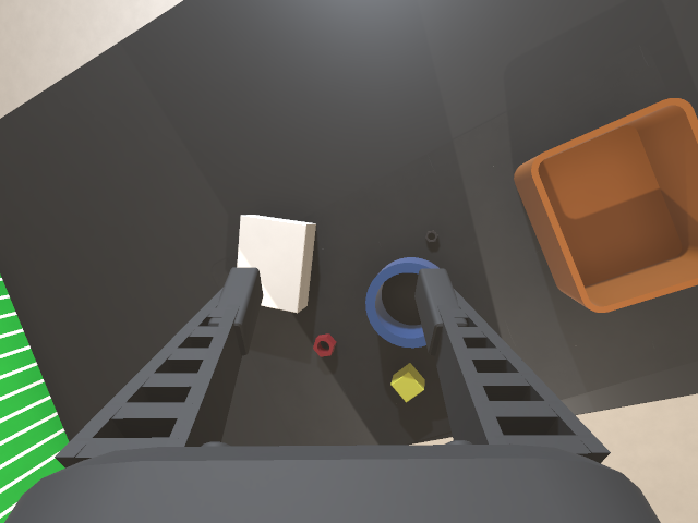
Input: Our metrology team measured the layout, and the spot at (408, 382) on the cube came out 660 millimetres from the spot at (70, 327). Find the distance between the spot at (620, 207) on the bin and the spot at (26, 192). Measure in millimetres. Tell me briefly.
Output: Straight line: 981 millimetres.
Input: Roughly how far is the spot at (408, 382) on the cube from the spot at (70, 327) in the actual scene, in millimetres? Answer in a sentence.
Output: I'll go with the given 660 millimetres.
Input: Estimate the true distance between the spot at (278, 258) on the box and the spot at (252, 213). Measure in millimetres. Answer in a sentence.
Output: I get 102 millimetres.
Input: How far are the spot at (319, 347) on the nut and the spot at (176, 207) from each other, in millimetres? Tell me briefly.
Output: 337 millimetres
